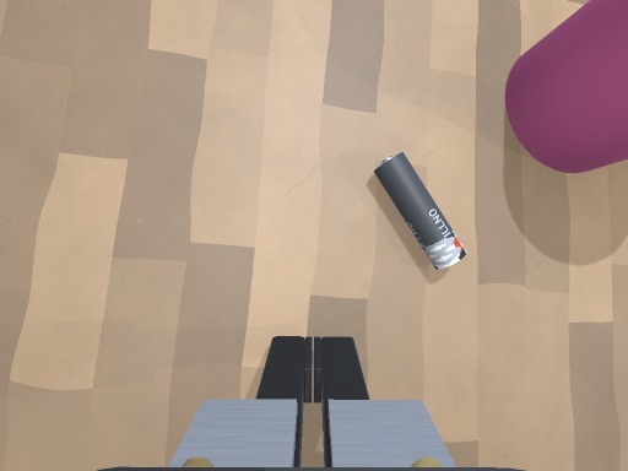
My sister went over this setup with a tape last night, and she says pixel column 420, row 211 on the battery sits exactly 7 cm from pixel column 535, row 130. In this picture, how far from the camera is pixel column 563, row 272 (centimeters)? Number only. 14.7
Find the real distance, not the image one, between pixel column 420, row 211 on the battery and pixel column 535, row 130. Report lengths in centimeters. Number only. 7
